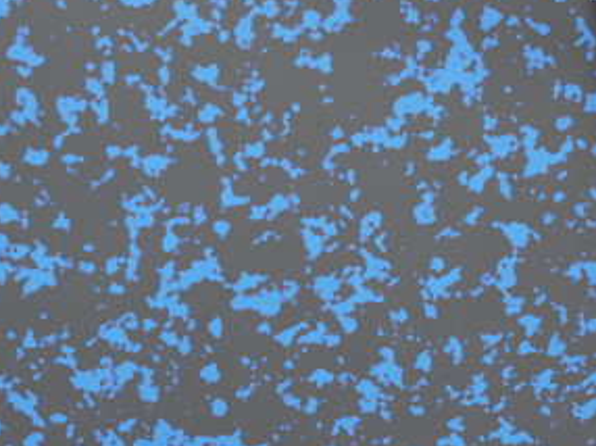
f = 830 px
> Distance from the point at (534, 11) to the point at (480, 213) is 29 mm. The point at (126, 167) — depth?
117 mm
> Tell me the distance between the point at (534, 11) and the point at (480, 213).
29 mm
